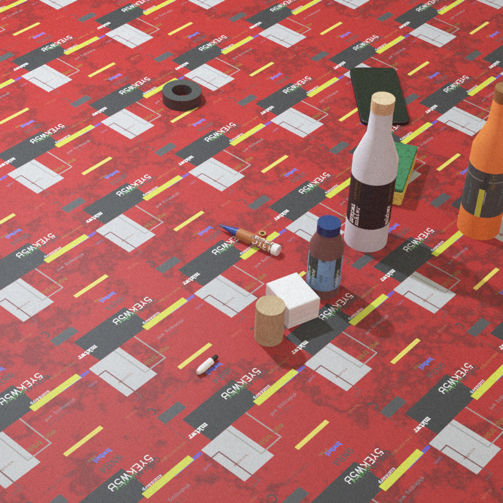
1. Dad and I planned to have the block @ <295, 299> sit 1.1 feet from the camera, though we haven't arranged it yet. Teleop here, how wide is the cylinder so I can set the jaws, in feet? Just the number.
0.1
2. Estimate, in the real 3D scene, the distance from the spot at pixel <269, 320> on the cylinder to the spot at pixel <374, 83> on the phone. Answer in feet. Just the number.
2.1
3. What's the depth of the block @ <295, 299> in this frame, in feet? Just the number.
5
